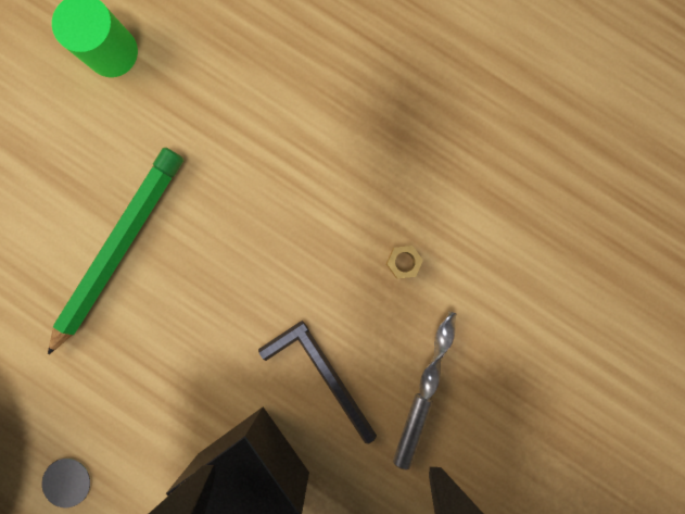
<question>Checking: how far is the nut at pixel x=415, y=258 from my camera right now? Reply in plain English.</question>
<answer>The range from the camera to the nut at pixel x=415, y=258 is 0.176 m.</answer>
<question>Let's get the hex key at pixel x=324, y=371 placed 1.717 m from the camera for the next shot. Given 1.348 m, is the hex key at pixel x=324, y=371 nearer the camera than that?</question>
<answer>Yes.</answer>
